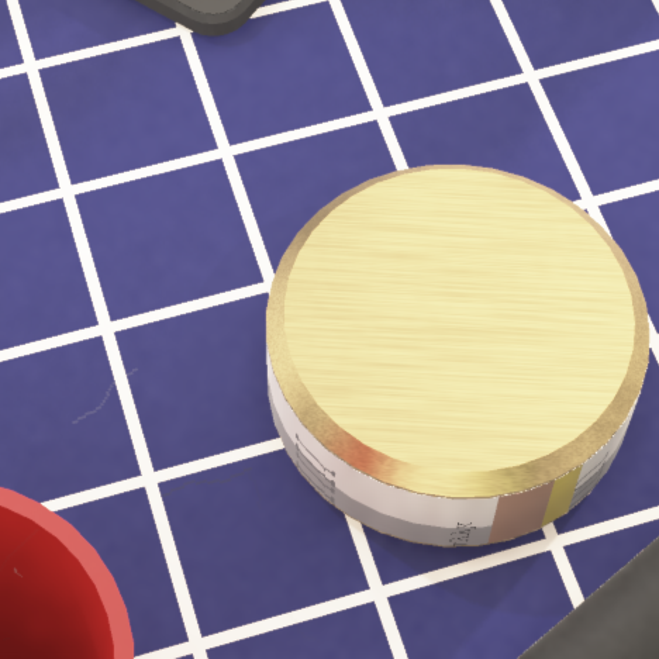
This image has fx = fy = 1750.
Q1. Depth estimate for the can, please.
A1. Roughly 379 mm.

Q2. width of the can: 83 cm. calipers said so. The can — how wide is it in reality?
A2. That 83 cm doesn't fit this picture. I'd estimate 83 mm.

